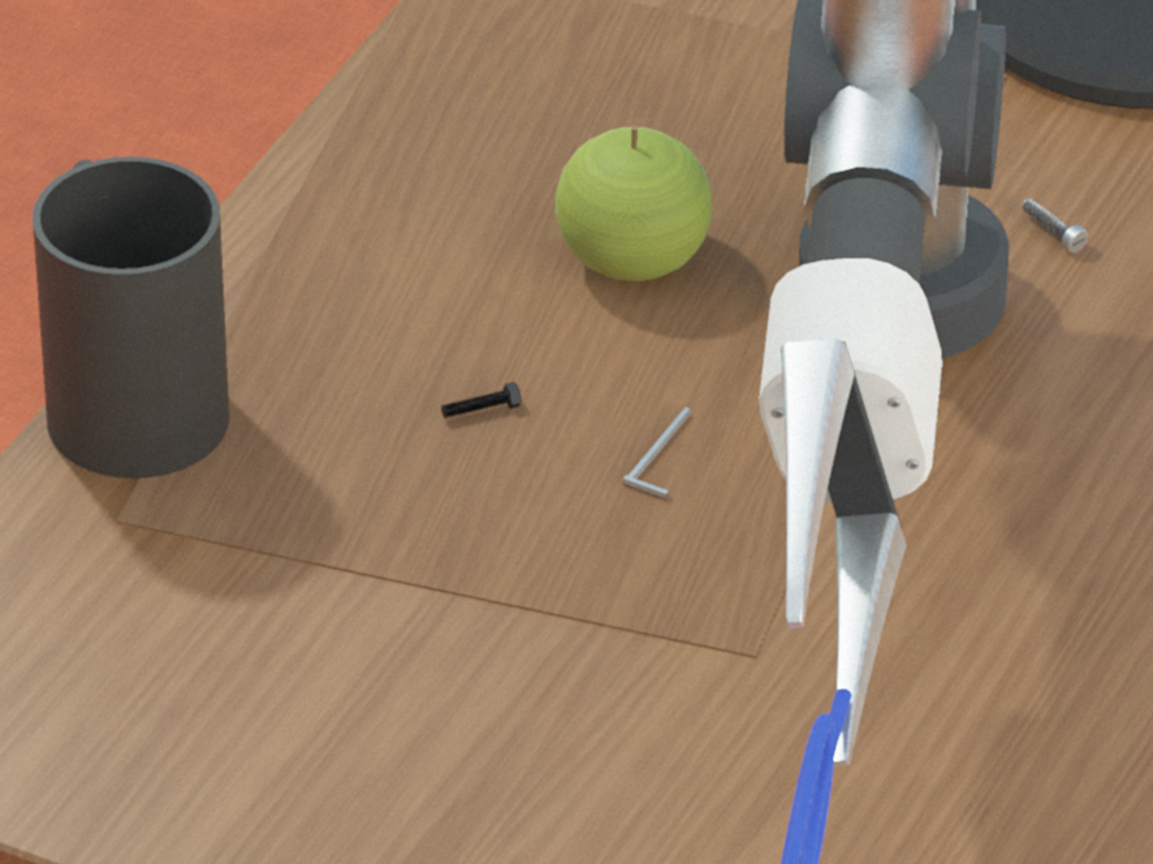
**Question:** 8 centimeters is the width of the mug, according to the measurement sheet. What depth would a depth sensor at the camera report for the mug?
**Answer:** ~281 centimeters

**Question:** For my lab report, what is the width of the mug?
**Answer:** 8 centimeters

